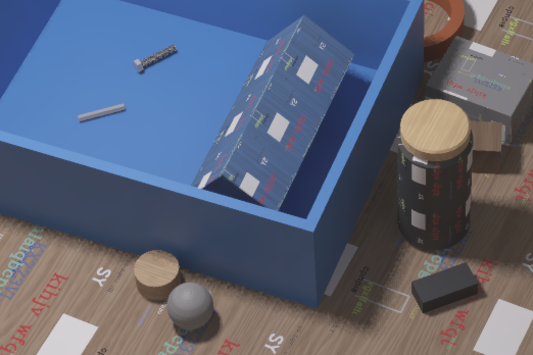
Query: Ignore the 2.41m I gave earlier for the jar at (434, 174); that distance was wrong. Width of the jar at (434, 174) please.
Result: 0.07m
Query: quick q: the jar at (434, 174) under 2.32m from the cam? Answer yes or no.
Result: yes
